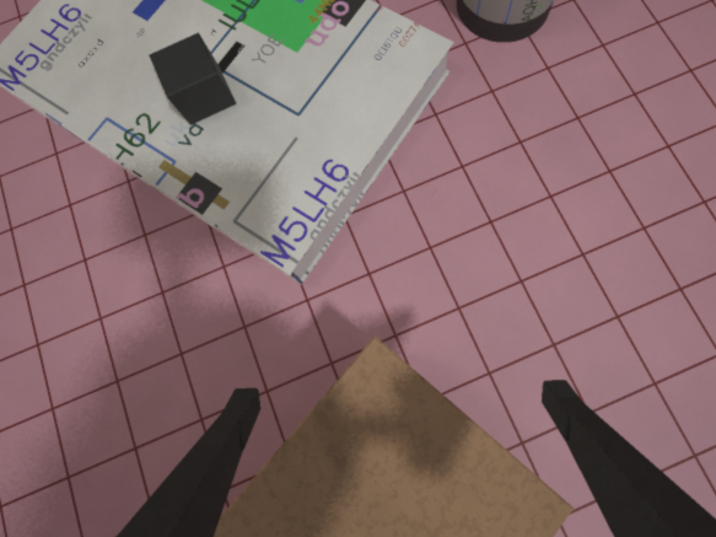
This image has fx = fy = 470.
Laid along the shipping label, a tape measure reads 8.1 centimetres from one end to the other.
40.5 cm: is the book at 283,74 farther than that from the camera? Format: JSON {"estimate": false}
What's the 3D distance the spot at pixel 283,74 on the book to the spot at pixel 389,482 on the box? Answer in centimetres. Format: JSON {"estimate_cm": 20.6}
